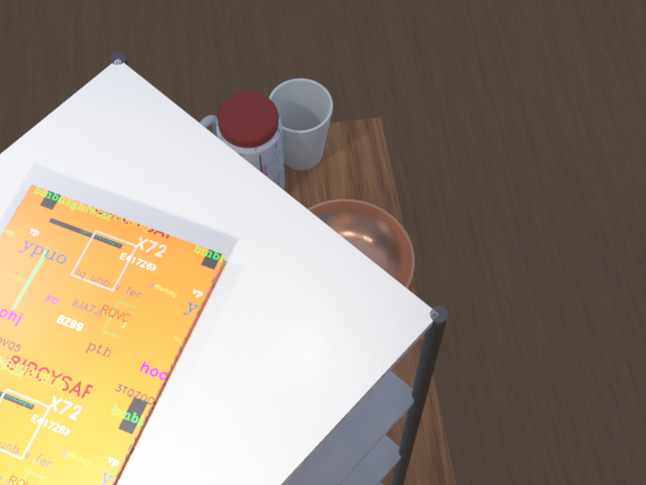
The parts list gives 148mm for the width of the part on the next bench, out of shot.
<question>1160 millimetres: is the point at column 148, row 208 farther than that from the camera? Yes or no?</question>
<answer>No</answer>
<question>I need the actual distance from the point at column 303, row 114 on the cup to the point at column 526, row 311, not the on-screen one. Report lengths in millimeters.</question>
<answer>1067</answer>
